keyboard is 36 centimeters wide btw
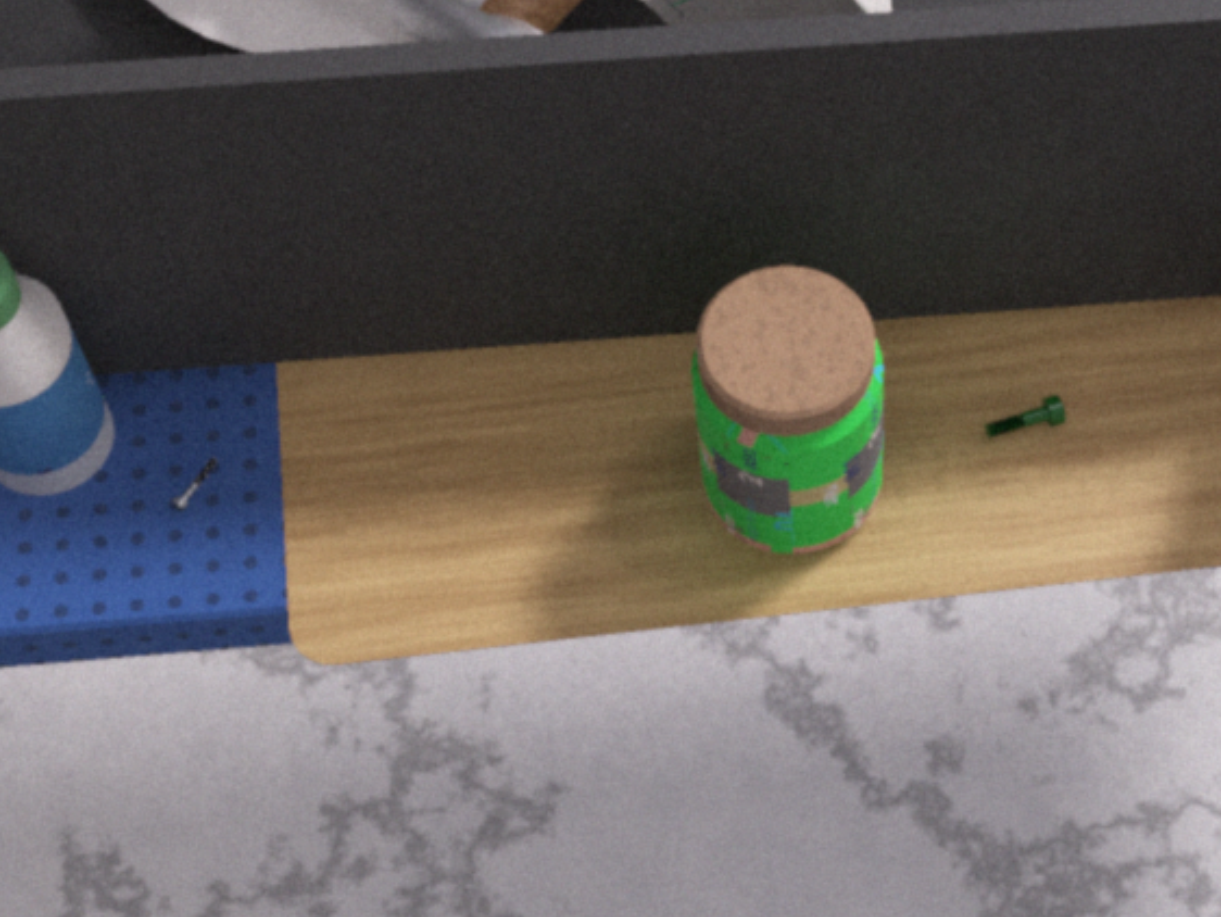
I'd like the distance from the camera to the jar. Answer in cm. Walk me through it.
True size ≈ 6.3 cm
Endpoints: (696, 409), (880, 409)
Size in pixels = 880 − 696 = 184 px
Focal length ≈ 2930 px
Distance = focal length × true size / size in pixels = 2930 × 6.3 / 184 = 100.3 cm
